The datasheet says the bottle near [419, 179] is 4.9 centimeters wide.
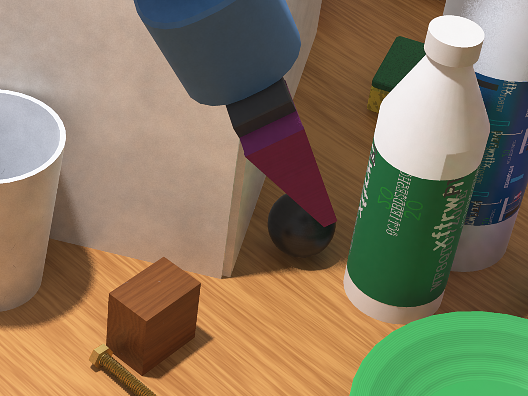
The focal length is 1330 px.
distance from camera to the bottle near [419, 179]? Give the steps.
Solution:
True size = 4.9 cm (as stated)
Endpoints: (369, 154), (475, 184)
Size in the image = √((475 − 369)² + (184 − 154)²) = 110 px
Distance from the camera = focal length × true size ÷ size in the image = 1330 × 4.9 ÷ 110 = 59.2 cm
